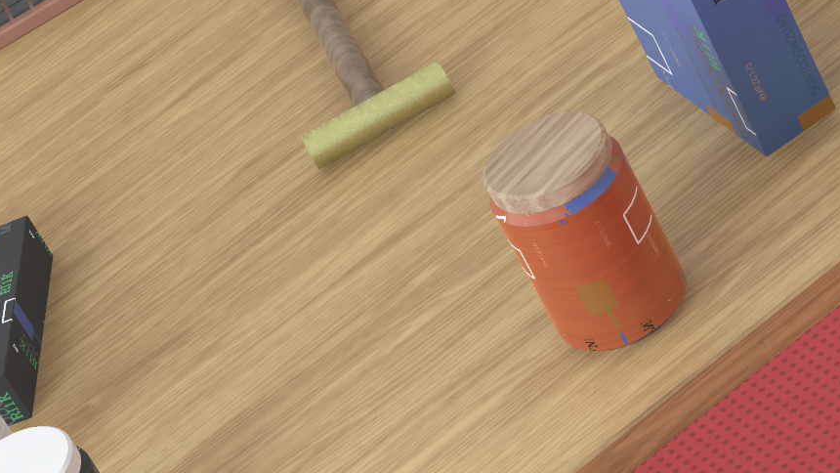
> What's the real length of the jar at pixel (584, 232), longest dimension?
0.15 m
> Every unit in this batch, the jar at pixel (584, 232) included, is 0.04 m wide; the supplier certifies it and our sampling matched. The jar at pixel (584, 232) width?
0.04 m
